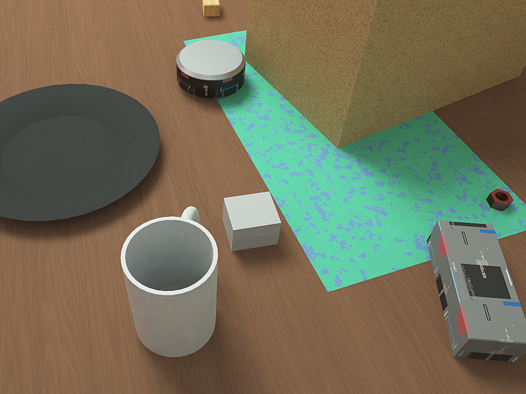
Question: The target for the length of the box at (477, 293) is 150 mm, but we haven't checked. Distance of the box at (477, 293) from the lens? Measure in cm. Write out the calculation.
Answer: Actual size ≈ 12.1 cm
Edge pixels: (464, 222), (496, 360)
Size in the image = sqrt((496 - 464)^2 + (360 - 222)^2) = 142 px
Focal length ≈ 500 px
Depth = focal length * actual size / size in the image = 500 * 12.1 / 142 = 42.6 cm
